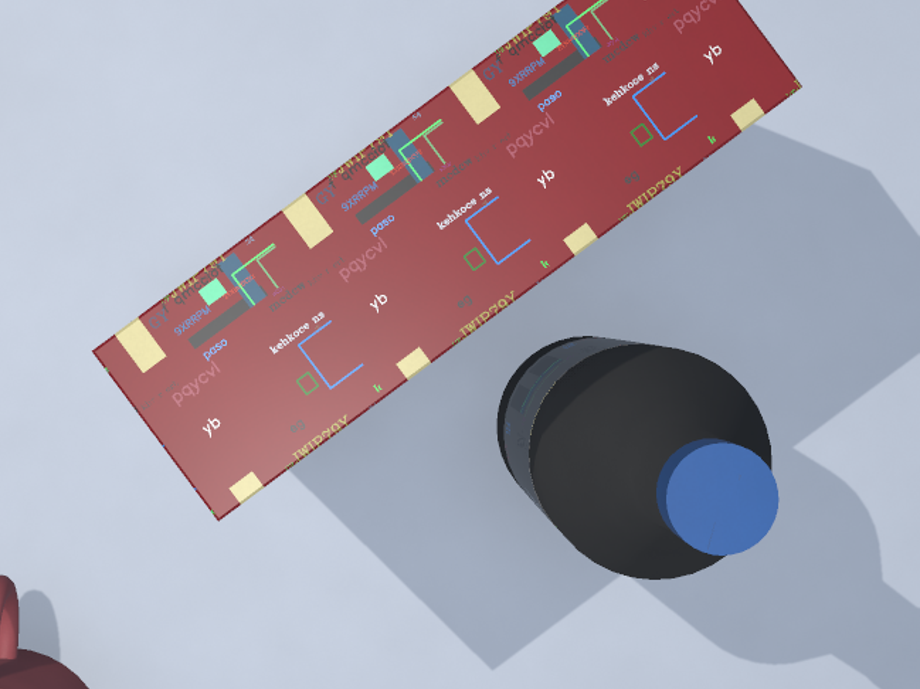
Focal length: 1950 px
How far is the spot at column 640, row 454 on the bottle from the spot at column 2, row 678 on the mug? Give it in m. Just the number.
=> 0.3
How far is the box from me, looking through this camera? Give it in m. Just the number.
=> 0.54
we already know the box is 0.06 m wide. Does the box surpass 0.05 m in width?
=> yes
